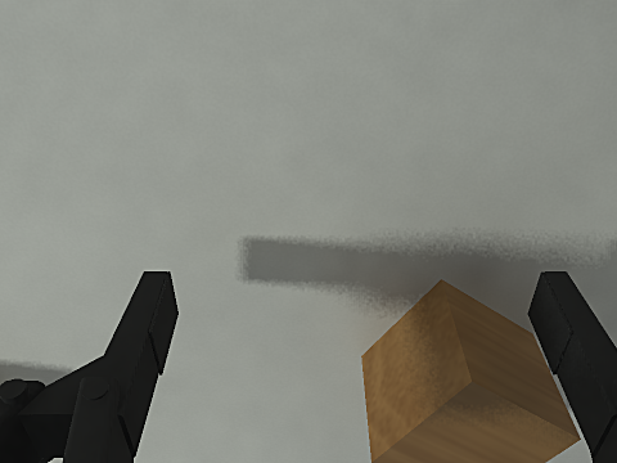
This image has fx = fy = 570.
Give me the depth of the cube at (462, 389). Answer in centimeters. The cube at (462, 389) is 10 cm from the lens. 10
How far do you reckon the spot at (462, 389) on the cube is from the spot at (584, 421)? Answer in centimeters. 2
